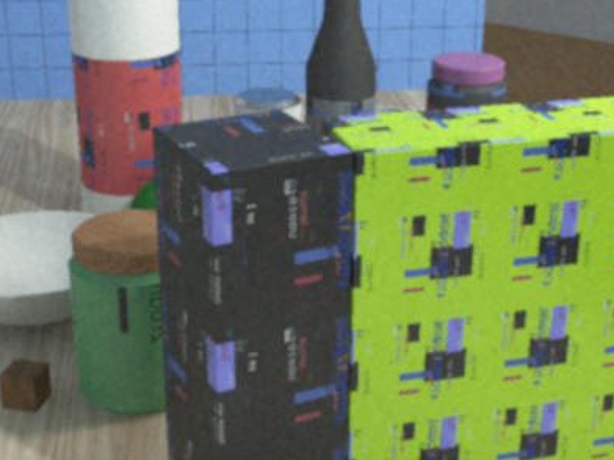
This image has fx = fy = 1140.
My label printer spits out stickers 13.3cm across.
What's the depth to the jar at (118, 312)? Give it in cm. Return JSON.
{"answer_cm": 67.6}
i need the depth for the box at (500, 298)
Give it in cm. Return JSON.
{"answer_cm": 58}
